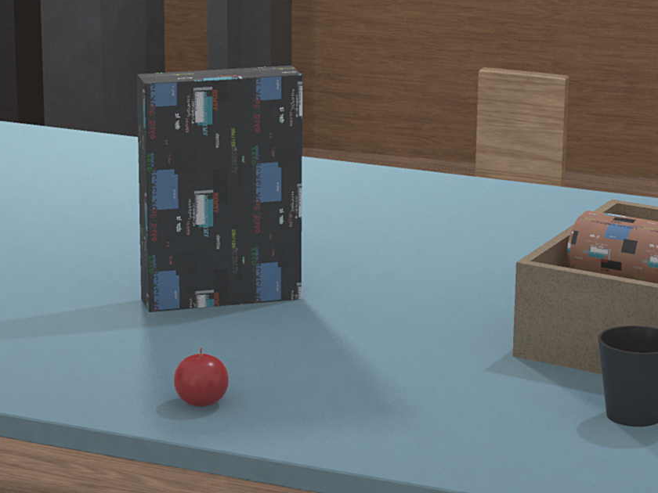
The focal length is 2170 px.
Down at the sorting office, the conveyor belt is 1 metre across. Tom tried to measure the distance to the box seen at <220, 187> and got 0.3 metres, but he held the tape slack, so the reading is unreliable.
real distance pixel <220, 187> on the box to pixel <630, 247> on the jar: 0.5 metres
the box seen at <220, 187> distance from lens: 2.7 metres
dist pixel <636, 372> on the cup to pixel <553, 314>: 0.2 metres
